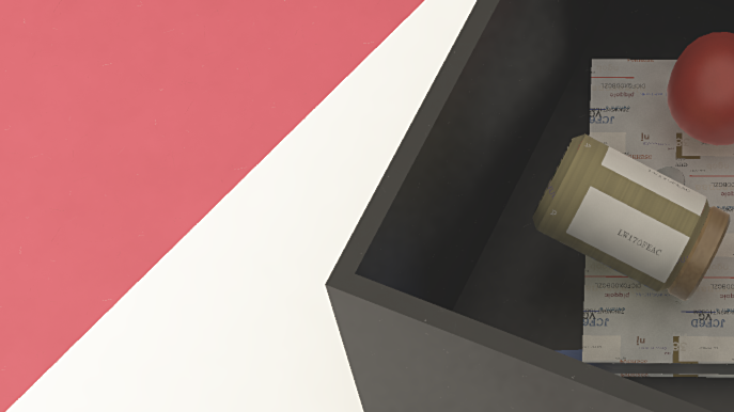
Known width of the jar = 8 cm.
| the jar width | 8 cm |
